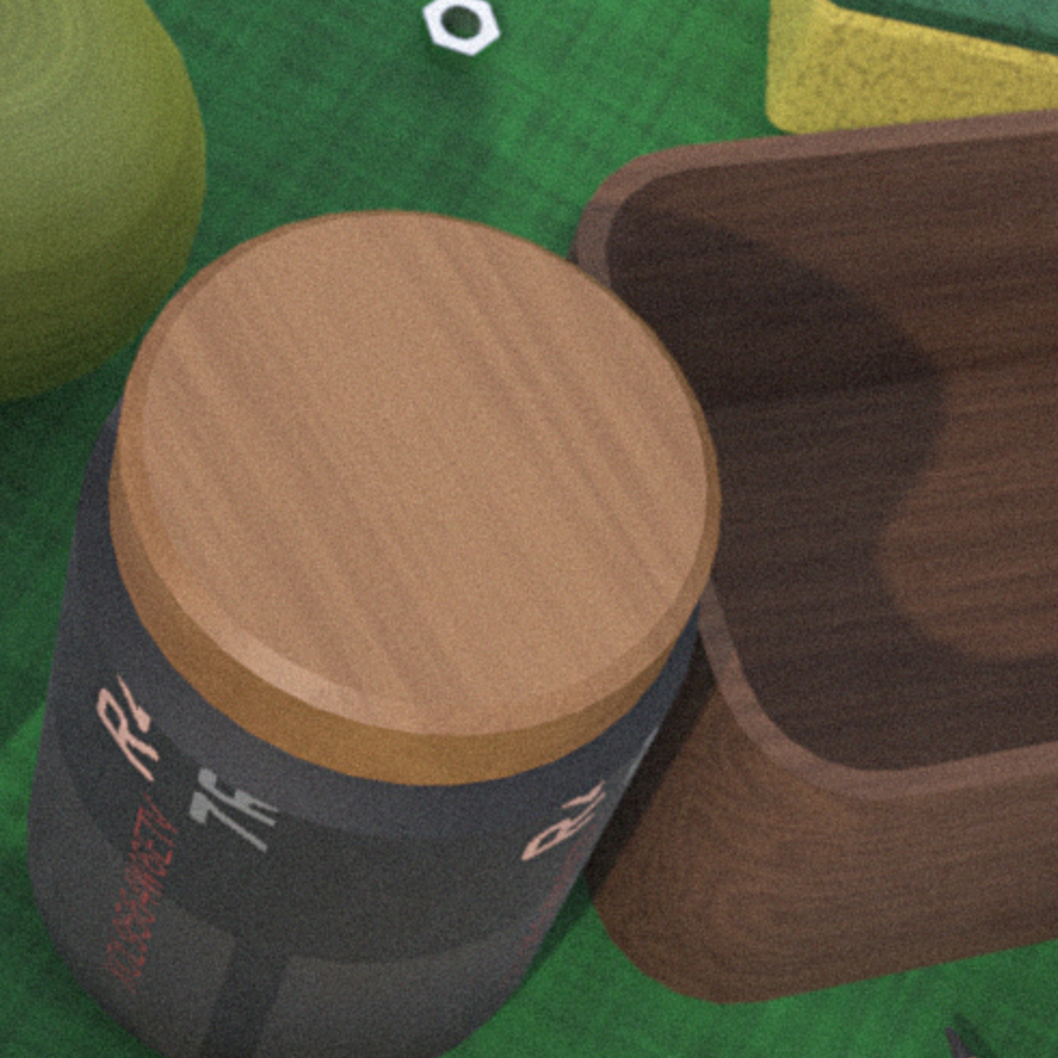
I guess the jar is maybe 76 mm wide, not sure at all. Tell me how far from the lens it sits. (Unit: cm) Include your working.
Actual size ≈ 6.1 cm
Edges: (76, 520), (626, 781)
Size in the image = √((626 − 76)² + (781 − 520)²) = 609 px
Focal length ≈ 3160 px
Distance from the camera = focal length × actual size ÷ size in the image = 3160 × 6.1 ÷ 609 = 31.7 cm
